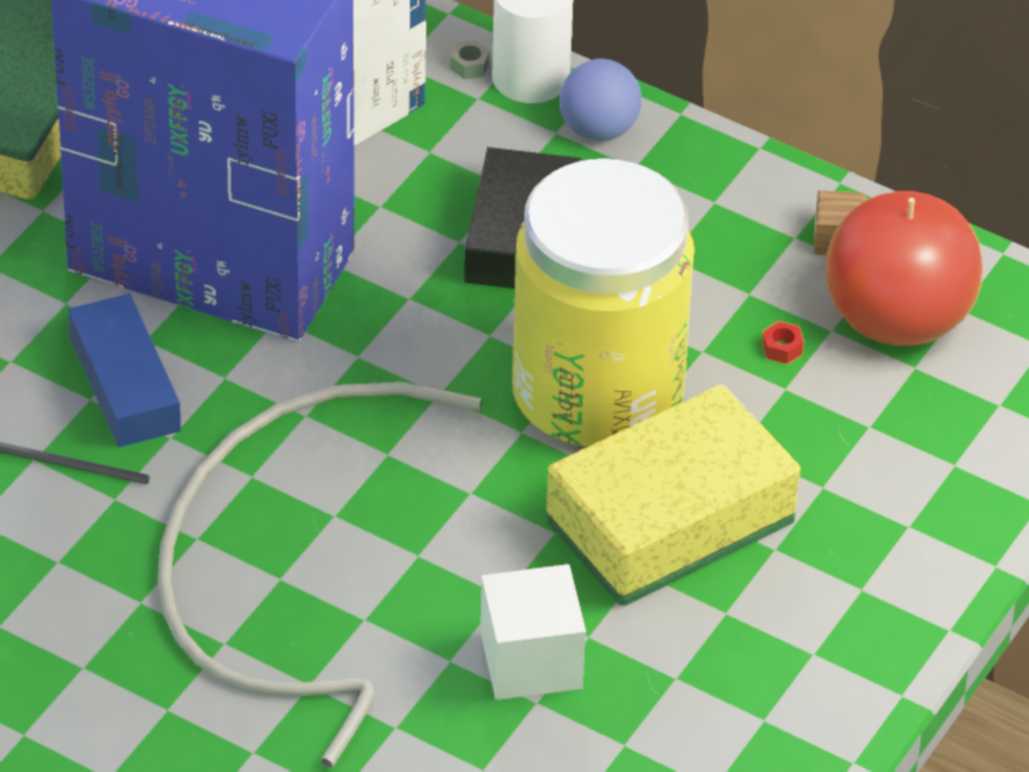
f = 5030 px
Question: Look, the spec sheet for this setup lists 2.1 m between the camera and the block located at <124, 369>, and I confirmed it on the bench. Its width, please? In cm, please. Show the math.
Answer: Depth = 210.0 cm (from the question)
Endpoints: (91, 384), (157, 355)
Span in pixels = √((157 - 91)² + (384 - 355)²) = 72 px
Real span = depth · span in pixels / focal length = 210.0 · 72 / 5030 = 3.0 cm
